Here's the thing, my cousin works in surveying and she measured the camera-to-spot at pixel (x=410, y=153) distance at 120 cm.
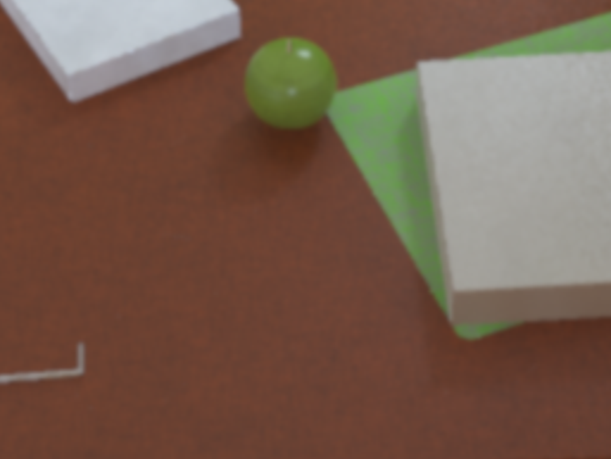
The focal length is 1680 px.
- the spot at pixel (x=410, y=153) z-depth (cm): 120
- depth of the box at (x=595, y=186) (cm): 112.5
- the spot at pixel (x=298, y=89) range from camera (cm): 117.5
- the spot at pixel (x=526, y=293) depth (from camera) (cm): 107.3
